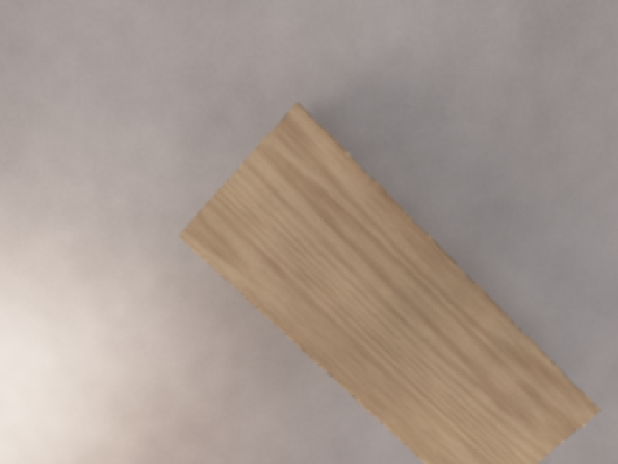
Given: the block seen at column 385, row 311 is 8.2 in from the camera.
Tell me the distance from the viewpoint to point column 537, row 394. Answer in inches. 8.2 in.
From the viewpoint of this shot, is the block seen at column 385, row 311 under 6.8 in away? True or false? False.
